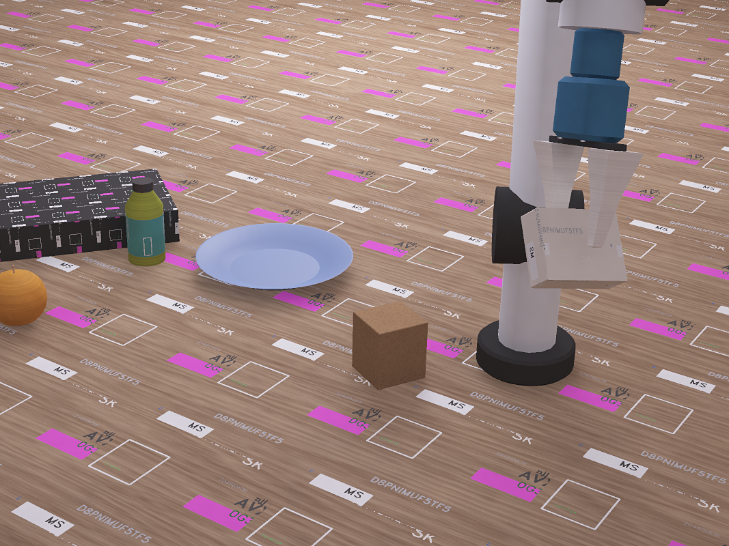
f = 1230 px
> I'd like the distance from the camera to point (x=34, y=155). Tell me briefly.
Maybe 220.8 centimeters.
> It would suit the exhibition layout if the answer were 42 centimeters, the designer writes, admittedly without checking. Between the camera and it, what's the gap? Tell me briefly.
Estimated at 220.8 centimeters.
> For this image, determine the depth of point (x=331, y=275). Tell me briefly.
174.3 centimeters, roughly.
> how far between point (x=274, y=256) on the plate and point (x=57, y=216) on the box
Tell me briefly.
Estimated: 32.9 centimeters.
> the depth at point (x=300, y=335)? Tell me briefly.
Depth: 162.2 centimeters.
